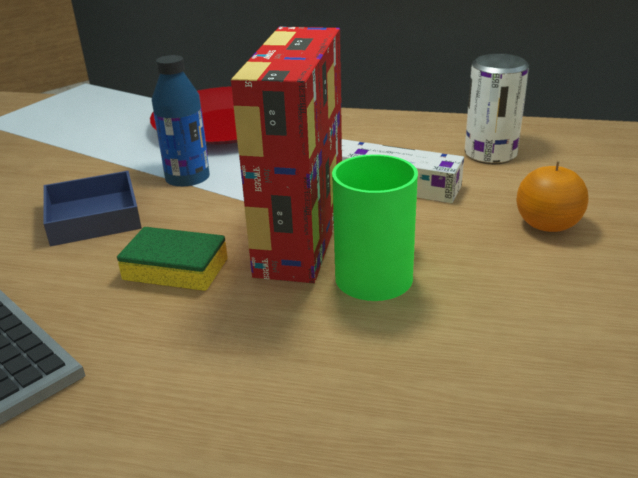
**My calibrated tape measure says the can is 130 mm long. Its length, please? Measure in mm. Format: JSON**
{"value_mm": 130}

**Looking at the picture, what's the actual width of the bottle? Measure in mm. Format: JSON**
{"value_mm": 53}

